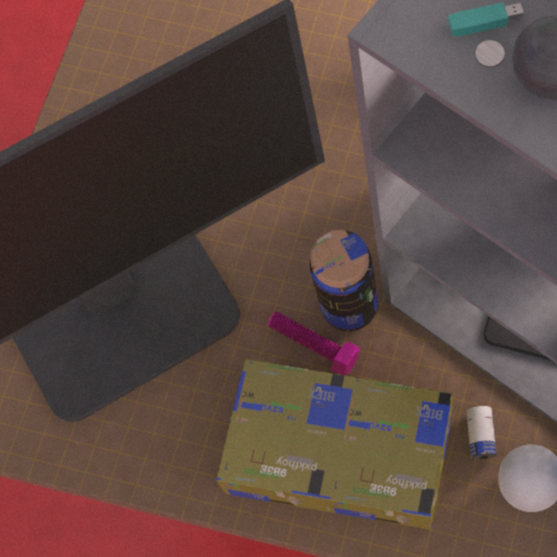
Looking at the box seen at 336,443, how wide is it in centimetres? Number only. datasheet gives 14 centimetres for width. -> 14
